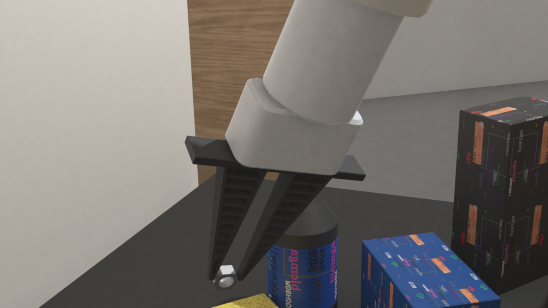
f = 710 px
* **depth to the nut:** 49.8 cm
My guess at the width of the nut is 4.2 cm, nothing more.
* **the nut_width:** 1.6 cm
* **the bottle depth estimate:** 62.5 cm
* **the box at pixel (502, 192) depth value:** 65.9 cm
